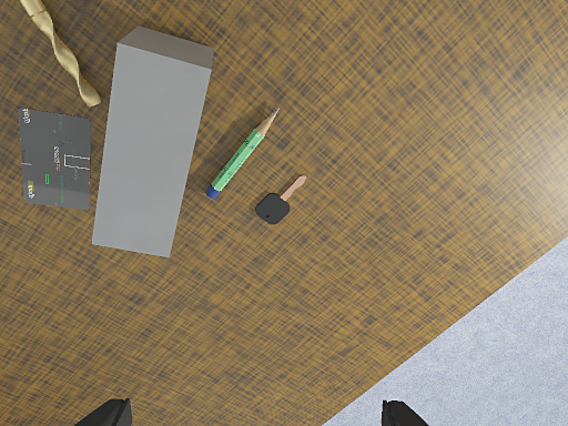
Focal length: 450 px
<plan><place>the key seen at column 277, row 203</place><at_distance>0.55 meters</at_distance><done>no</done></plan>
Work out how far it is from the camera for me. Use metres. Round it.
0.42
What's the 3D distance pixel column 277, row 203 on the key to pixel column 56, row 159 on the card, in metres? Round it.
0.2
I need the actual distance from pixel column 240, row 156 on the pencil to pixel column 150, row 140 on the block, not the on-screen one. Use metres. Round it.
0.1
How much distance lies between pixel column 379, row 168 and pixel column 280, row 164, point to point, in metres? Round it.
0.09
